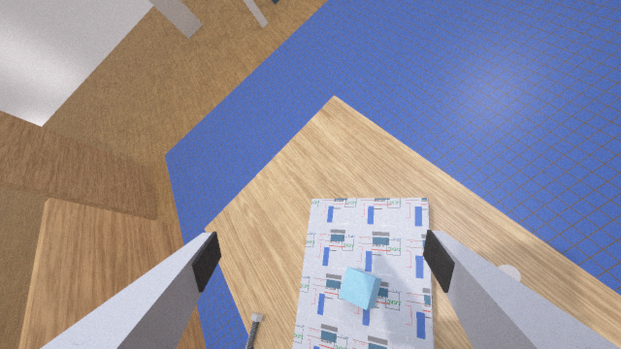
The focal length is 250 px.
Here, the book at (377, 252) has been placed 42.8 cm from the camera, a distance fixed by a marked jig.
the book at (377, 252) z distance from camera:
42.8 cm
